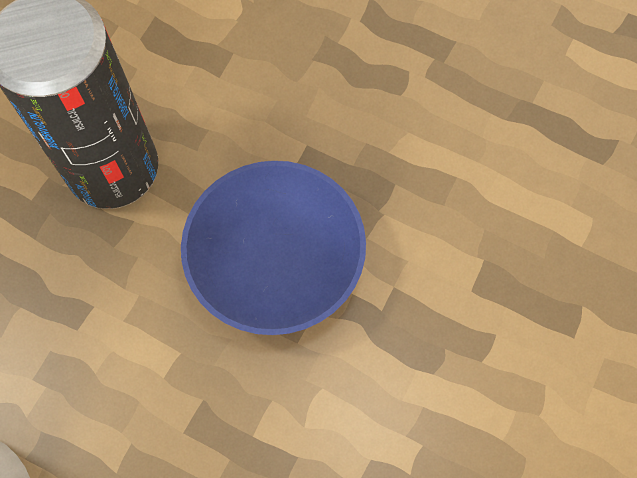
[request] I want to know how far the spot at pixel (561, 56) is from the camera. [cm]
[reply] Approximately 52.9 centimetres.
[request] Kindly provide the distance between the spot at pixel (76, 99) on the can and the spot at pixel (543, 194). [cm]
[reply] Approximately 25.9 centimetres.
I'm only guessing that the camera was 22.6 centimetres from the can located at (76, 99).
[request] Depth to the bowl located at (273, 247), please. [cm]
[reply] Approximately 48.5 centimetres.
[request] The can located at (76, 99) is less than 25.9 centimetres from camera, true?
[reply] No.
